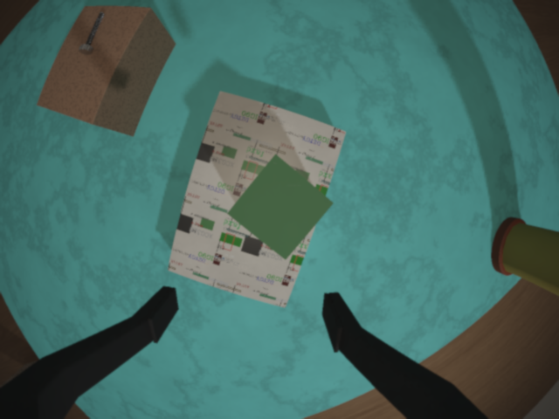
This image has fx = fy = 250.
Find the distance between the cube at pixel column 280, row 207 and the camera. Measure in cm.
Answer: 17.3 centimetres.
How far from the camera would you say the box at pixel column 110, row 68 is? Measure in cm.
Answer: 15.7 centimetres.
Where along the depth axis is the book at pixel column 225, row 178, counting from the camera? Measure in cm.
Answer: 22.1 centimetres.
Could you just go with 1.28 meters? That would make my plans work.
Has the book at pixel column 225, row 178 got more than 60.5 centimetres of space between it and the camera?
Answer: No.
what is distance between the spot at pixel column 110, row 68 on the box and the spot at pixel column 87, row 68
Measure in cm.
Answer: 3 centimetres.
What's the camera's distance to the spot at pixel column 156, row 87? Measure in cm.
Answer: 23.3 centimetres.
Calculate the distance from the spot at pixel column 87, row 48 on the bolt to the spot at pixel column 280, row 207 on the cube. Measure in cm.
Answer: 22.4 centimetres.
